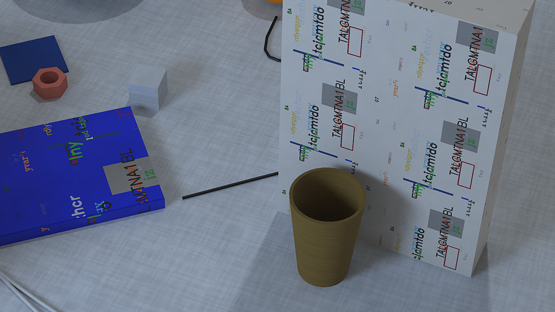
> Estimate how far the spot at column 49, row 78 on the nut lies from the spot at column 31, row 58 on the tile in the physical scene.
Around 4.4 centimeters.
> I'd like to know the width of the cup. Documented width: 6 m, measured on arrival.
I think there's been a mix-up: it looks like 6 centimeters, not 6 m.
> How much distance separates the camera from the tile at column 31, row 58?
143.4 centimeters, roughly.
